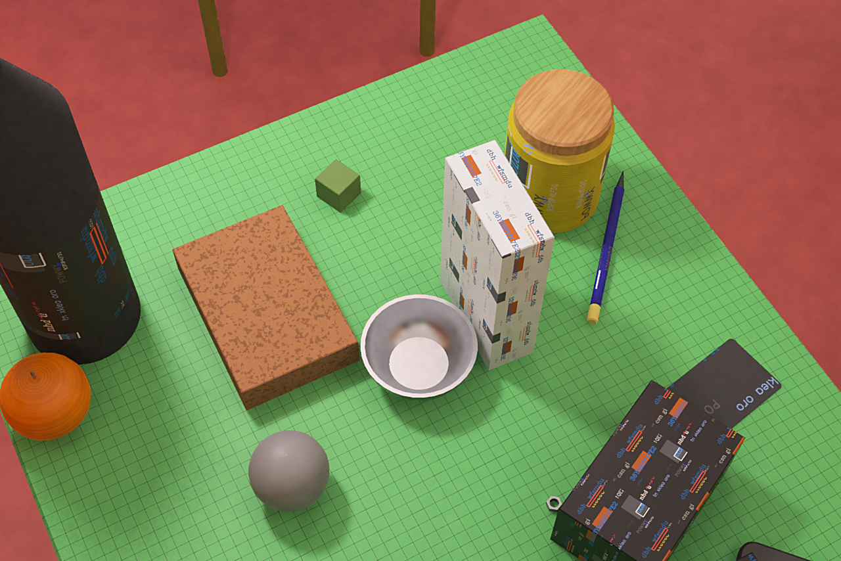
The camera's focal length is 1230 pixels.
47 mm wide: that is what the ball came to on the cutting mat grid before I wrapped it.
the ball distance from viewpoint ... 709 mm.
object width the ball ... 47 mm.
